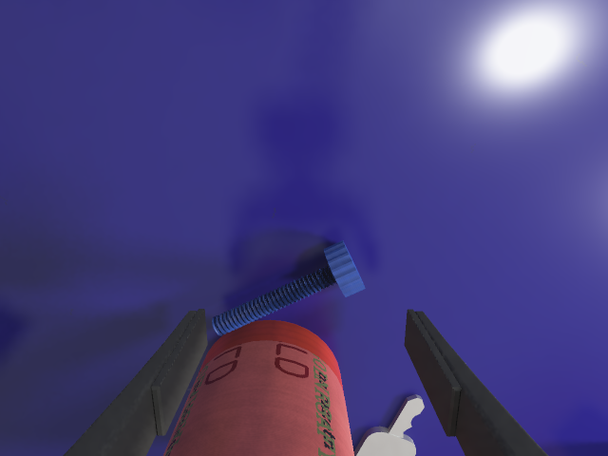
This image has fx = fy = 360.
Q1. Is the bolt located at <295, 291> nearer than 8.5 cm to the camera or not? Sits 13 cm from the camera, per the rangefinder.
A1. no

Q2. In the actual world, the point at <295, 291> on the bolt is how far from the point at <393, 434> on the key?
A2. 8.6 cm

